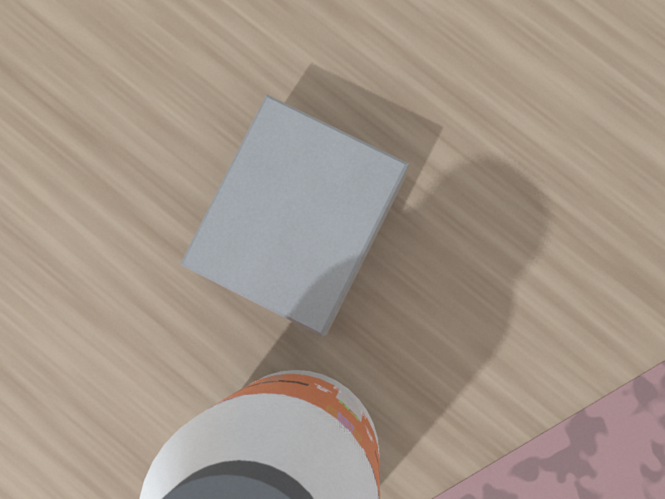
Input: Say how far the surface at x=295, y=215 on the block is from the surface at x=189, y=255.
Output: 1.1 inches
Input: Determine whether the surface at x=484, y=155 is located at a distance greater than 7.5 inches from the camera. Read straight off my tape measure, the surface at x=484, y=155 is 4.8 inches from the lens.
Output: no
